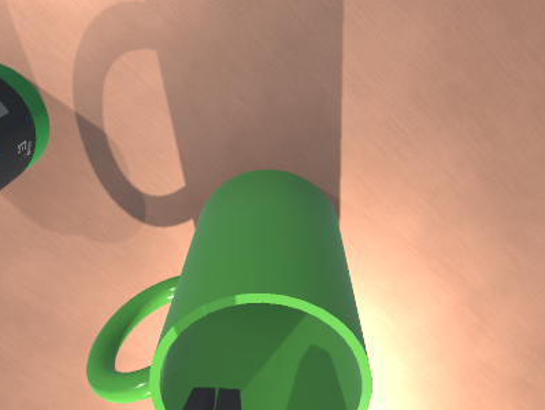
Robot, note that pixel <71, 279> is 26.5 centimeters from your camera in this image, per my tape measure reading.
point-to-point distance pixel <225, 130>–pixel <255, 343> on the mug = 8.7 centimeters.
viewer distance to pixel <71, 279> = 26.5 centimeters.
